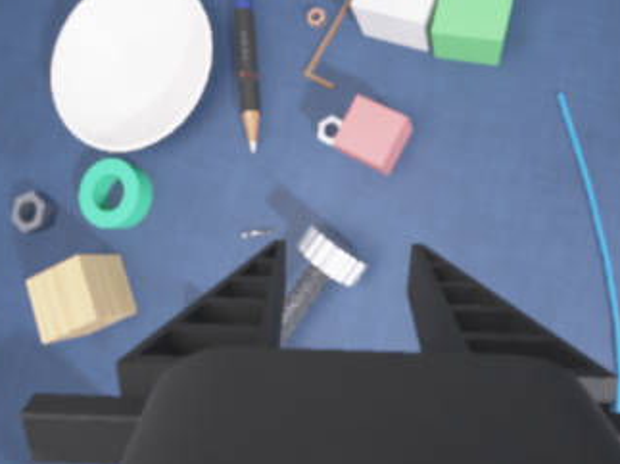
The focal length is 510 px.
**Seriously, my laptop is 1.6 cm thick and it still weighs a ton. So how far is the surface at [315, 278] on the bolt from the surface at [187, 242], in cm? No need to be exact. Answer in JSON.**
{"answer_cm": 13}

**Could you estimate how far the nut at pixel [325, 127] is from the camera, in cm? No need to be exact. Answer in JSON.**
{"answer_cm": 38}

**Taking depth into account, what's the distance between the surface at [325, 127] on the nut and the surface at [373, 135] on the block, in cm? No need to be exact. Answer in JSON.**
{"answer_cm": 5}

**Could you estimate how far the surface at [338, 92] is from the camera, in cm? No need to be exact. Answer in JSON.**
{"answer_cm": 39}

